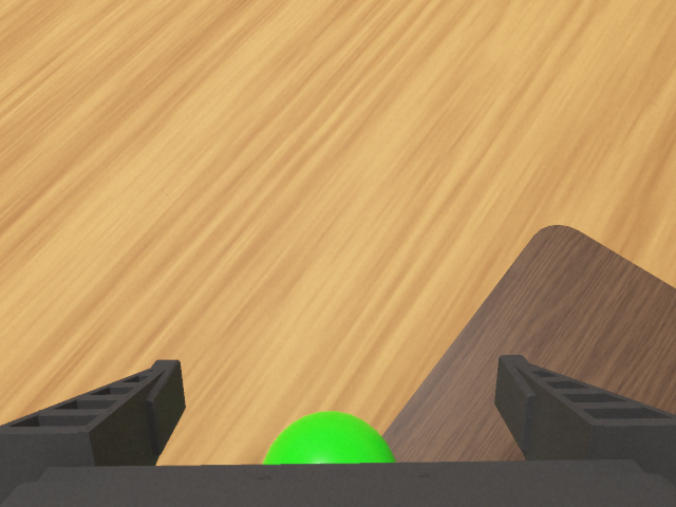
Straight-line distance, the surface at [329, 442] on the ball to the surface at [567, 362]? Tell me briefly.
~0.129 metres

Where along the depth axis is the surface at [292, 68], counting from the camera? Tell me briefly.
Somewhere near 0.317 metres.

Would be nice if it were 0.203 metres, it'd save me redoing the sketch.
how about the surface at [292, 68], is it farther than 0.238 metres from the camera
yes

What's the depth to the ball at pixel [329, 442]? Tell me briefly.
Somewhere near 0.168 metres.

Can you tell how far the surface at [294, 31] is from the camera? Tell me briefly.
Approximately 0.332 metres.

